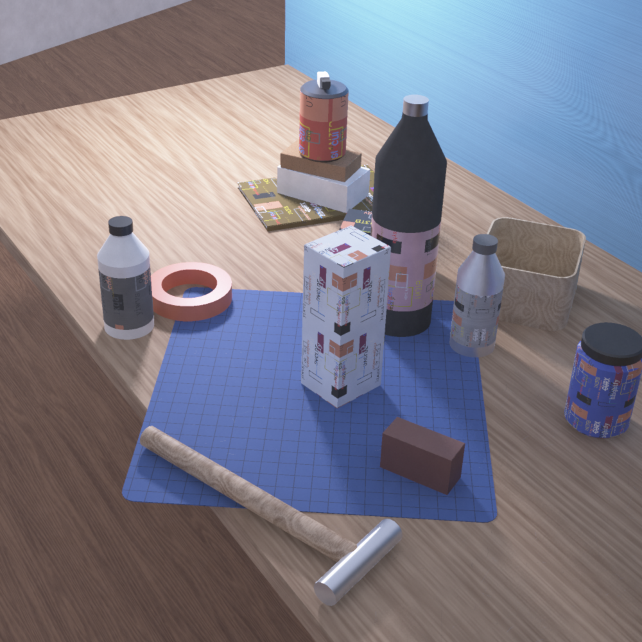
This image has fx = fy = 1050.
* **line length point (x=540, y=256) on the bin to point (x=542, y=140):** 9.2in.
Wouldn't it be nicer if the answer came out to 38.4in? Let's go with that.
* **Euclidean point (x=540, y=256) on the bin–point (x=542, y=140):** 9.2in.
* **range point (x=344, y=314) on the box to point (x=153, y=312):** 12.4in.
